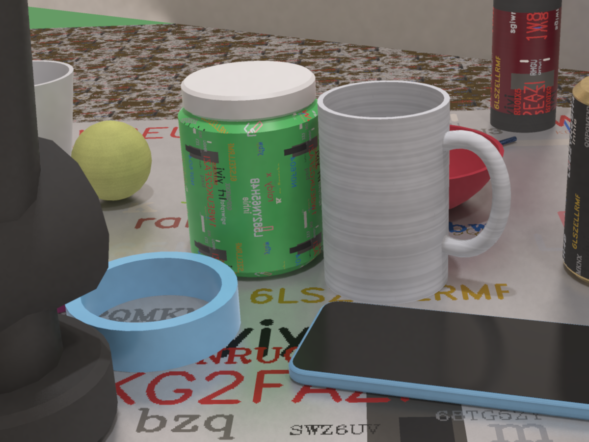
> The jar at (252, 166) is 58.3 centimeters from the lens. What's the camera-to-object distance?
58.3 centimeters
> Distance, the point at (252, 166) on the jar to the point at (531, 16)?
32.1 centimeters
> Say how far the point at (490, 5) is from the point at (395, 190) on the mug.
373.8 centimeters
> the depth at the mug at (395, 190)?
55.1 centimeters
